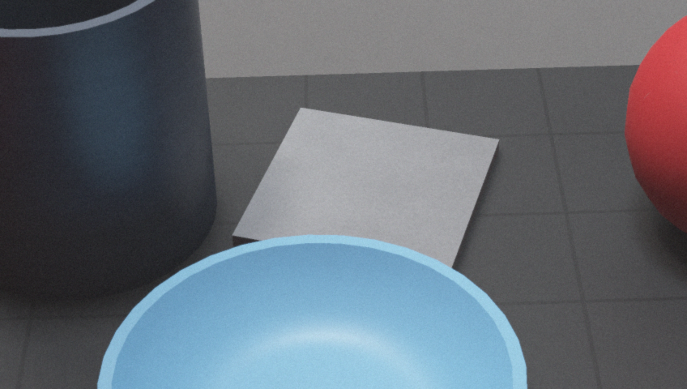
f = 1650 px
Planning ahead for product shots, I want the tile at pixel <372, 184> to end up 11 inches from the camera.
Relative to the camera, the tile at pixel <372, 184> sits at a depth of 17.1 inches.
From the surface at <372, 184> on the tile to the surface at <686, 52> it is 3.6 inches.
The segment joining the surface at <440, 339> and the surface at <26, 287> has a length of 4.1 inches.
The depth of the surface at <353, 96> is 18.6 inches.
